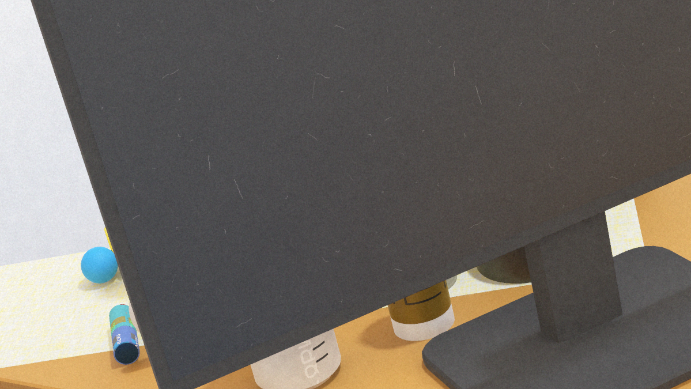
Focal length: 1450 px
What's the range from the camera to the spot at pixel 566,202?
It's about 991 mm away.

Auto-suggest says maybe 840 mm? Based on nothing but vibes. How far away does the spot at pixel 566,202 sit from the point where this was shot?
It's roughly 991 mm from the lens.

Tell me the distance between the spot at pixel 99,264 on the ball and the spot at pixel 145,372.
Around 178 mm.

